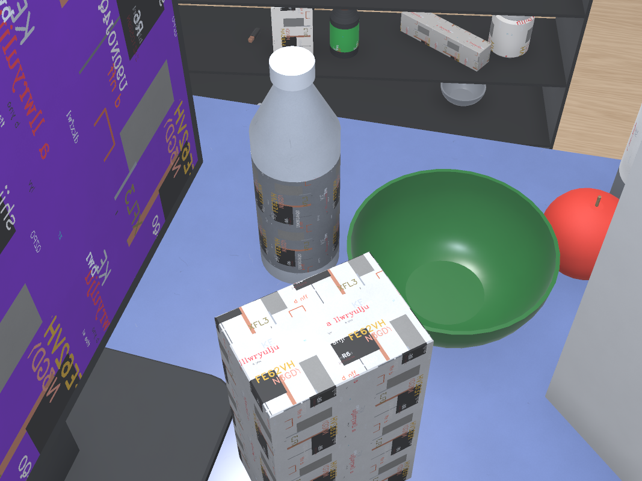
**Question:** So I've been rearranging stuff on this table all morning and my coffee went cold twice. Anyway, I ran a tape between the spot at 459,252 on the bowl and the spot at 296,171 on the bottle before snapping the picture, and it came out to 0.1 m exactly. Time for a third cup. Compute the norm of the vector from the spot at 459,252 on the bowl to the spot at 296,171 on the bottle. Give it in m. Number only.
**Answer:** 0.1

